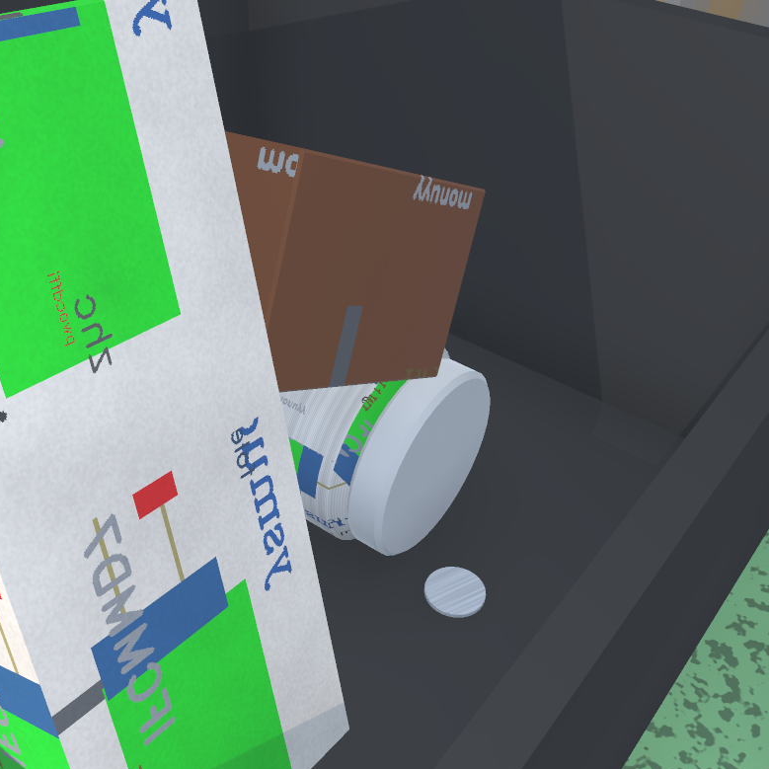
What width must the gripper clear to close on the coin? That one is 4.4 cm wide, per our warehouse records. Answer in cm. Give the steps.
True span ≈ 4.4 cm (your figure)
So the width is 4.4 cm.
